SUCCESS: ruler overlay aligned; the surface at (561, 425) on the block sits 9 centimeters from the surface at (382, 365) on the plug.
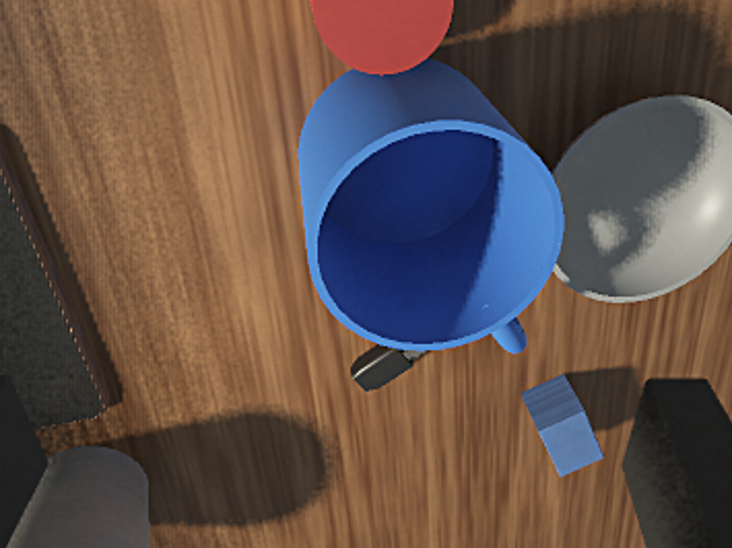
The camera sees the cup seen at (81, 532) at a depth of 29 centimeters.
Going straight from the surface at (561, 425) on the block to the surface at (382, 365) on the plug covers 9 centimeters.
